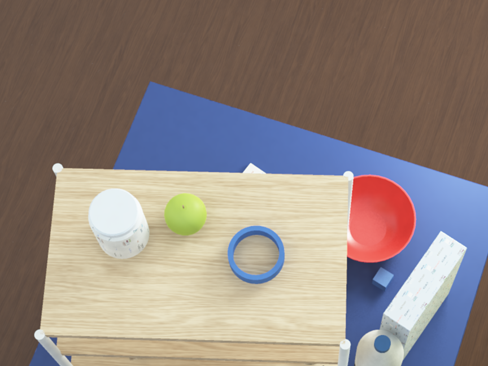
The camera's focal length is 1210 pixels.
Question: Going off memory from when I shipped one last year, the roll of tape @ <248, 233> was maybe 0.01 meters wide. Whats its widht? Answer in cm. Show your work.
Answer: Depth ≈ 196.9 cm
Edges: (227, 254), (284, 254)
Size in the image = 284 - 227 = 57 px
Actual size = depth × size in the image / focal length = 196.9 × 57 / 1210 = 9.3 cm
